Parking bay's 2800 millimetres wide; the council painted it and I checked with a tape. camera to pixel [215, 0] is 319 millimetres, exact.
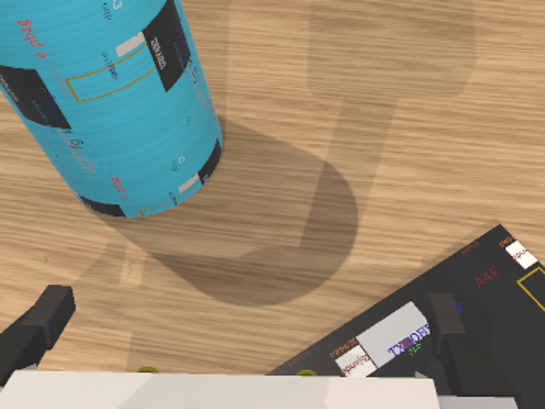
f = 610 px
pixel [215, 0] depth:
319 millimetres.
